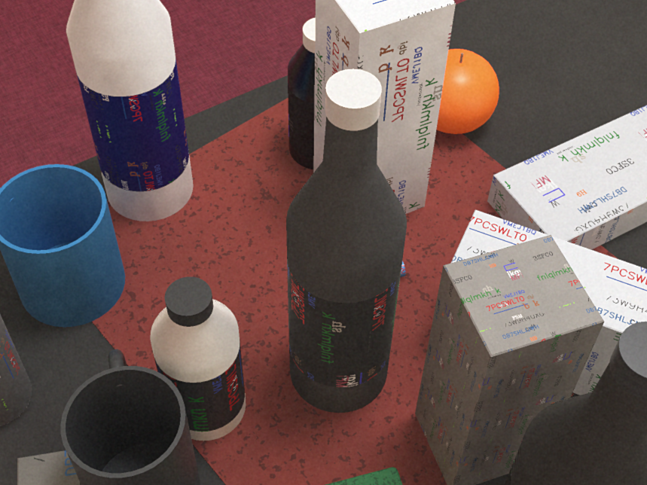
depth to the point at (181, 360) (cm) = 64.4
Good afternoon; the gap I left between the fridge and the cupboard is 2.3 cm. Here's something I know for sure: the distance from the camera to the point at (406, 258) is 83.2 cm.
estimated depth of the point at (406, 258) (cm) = 83.2
